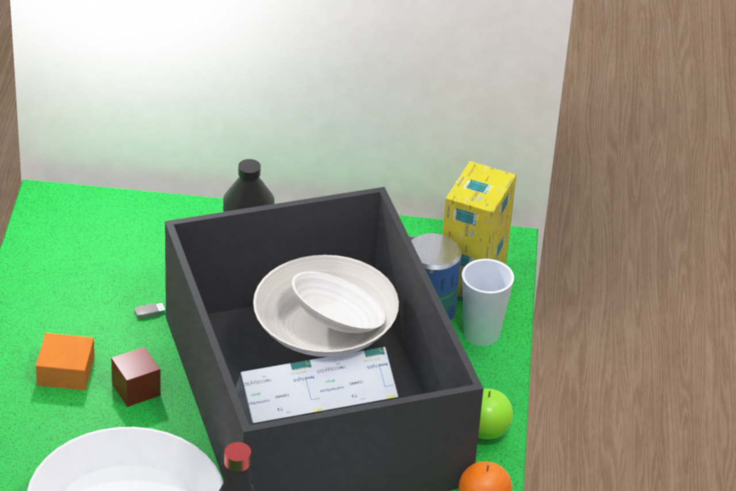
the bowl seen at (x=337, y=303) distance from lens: 3.05 meters
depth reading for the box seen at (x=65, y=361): 3.02 meters
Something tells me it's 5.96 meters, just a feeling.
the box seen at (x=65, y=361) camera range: 3.02 meters
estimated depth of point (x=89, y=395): 3.02 meters
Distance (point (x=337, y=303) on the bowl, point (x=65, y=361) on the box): 0.36 meters
